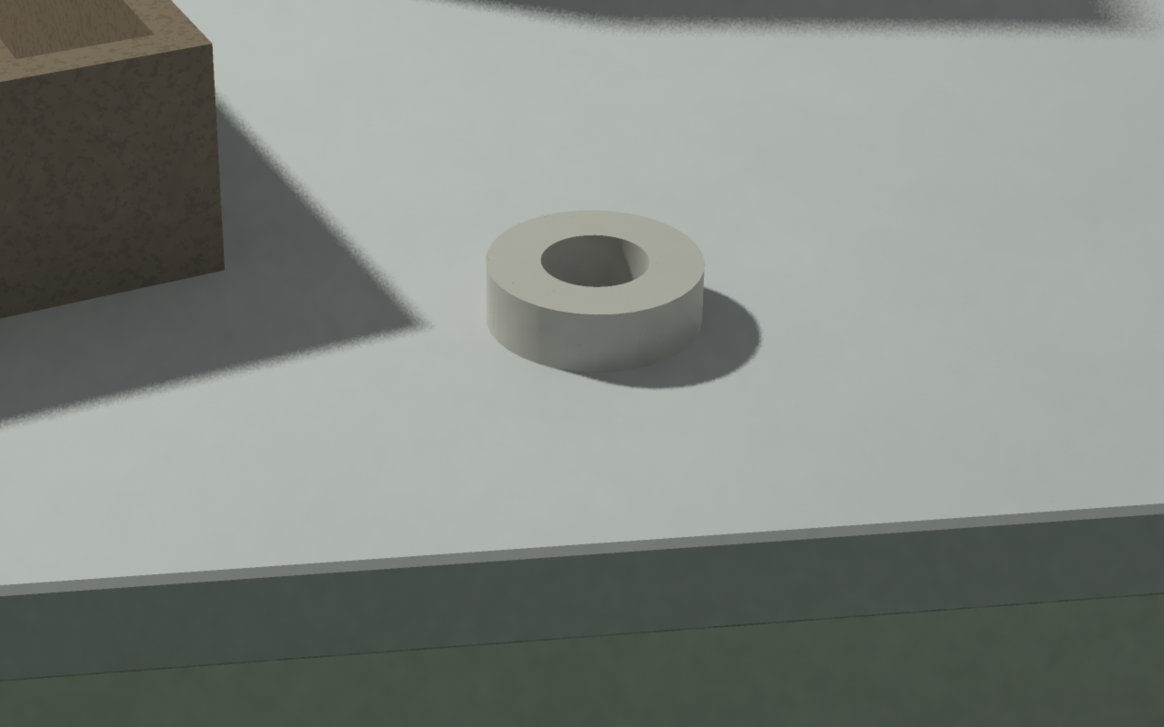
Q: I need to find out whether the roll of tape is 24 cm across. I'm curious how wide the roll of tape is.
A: About 6.3 cm across.
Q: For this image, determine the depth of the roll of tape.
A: Approximately 79.2 cm.
